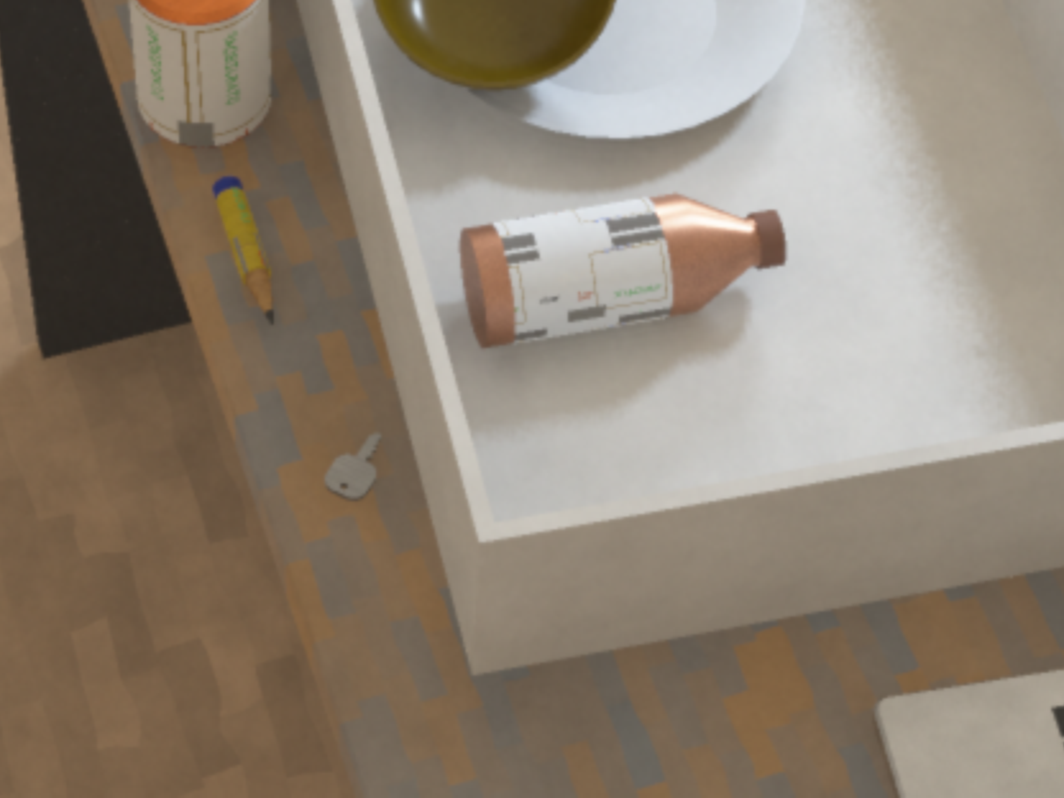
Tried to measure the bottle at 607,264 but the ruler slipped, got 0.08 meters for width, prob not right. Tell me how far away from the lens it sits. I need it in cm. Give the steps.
Actual span ≈ 6.2 cm
Edges: (614, 203), (634, 321)
Apparent span = √((634 - 614)² + (321 - 203)²) = 120 px
Focal length ≈ 3250 px
Depth = focal length × actual span / apparent span = 3250 × 6.2 / 120 = 167.9 cm
